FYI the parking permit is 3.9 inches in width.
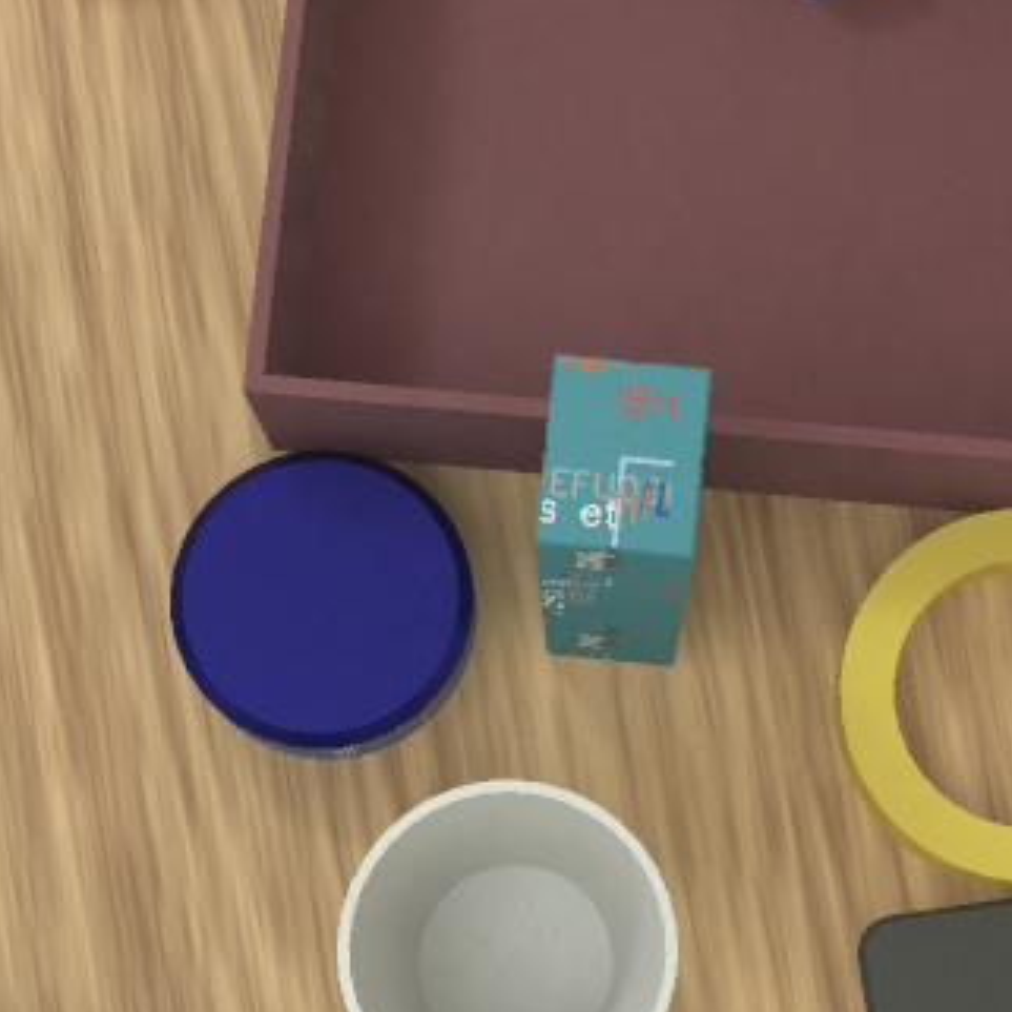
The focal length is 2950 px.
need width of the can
3 inches
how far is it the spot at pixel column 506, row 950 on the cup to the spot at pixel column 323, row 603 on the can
4 inches
